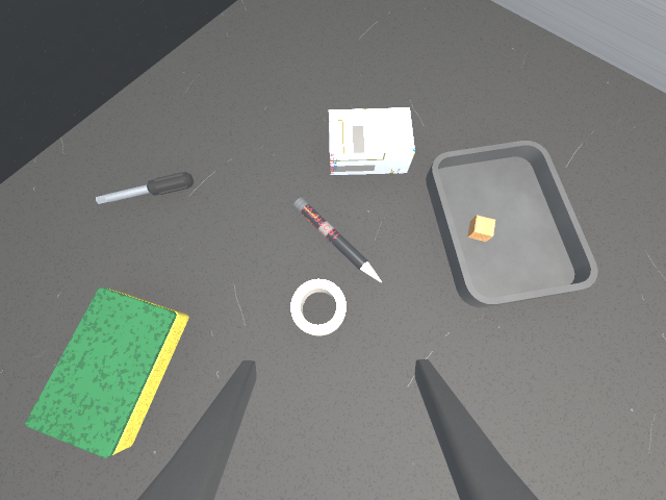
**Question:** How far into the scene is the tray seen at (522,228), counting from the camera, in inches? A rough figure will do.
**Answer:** 12 inches

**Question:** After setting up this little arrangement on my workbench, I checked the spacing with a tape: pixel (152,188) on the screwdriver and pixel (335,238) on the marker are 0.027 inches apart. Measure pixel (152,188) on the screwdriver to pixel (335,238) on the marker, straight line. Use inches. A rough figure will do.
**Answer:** That 0.027 inches doesn't fit this picture. I'd estimate 8 inches.

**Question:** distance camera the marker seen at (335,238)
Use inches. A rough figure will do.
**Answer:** 12 inches

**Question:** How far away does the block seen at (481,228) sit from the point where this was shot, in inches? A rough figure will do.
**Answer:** 12 inches

